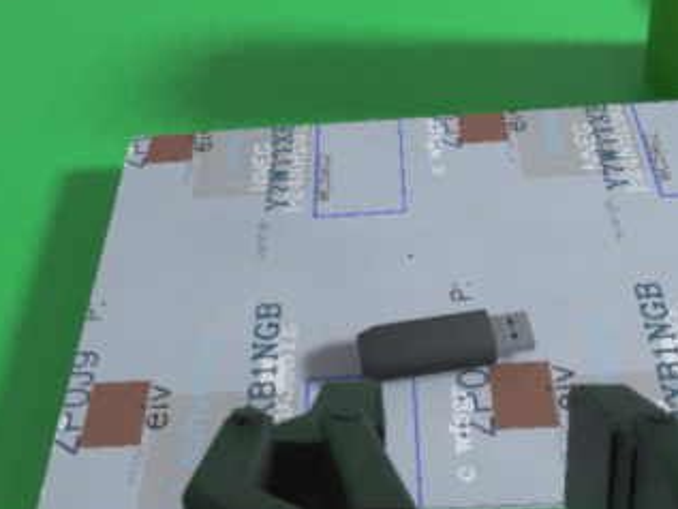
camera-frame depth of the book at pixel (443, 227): 28 cm
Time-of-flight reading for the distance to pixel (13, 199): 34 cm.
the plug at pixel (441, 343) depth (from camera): 24 cm
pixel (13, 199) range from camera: 34 cm
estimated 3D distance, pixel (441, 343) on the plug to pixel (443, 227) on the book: 6 cm
